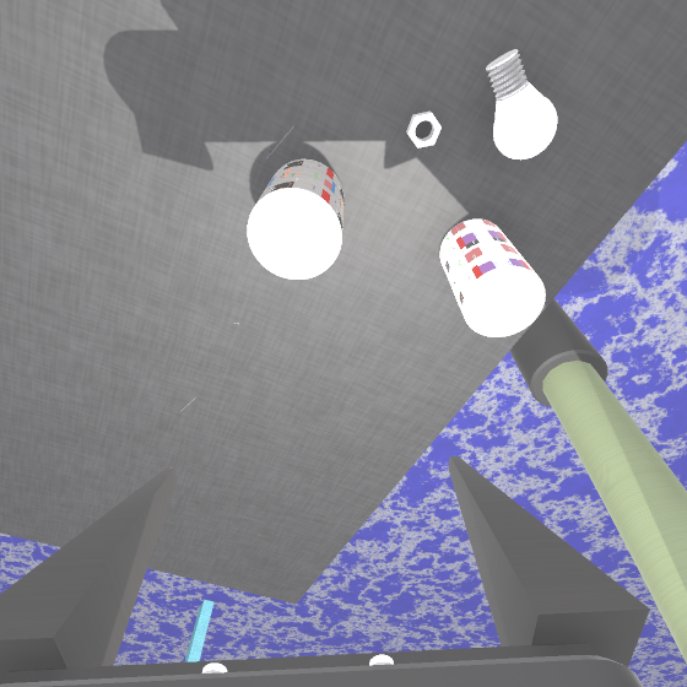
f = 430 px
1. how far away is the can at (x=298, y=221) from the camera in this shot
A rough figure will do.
32 centimeters
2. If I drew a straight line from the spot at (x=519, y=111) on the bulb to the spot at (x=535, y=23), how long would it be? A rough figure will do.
7 centimeters
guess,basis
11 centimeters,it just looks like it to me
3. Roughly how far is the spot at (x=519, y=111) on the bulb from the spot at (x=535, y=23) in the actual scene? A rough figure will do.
7 centimeters
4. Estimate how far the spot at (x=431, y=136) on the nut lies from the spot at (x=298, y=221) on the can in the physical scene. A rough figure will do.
15 centimeters
